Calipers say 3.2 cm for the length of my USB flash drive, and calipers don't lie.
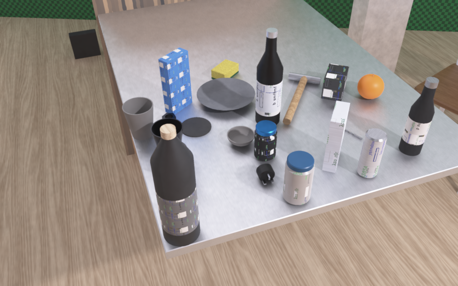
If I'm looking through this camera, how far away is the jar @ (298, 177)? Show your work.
Physical span ≈ 13.8 cm
Edges: (295, 204), (301, 150)
Apparent span = √((301 - 295)² + (204 - 150)²) = 54 px
Focal length ≈ 430 px
Distance = focal length · physical span / apparent span = 430 · 13.8 / 54 = 109.9 cm
